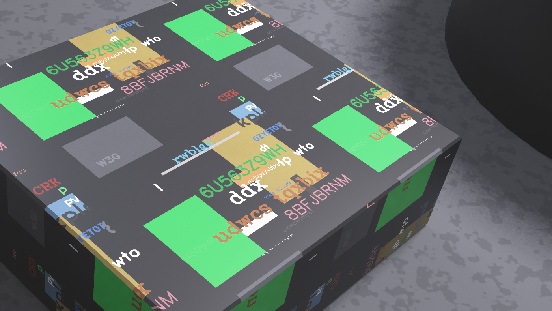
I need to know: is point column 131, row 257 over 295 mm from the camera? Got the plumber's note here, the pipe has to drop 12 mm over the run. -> No
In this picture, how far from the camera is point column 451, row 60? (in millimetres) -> Approx. 376 mm
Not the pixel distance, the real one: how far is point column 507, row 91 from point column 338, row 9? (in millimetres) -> Approx. 96 mm
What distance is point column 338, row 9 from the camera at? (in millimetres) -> Approx. 395 mm
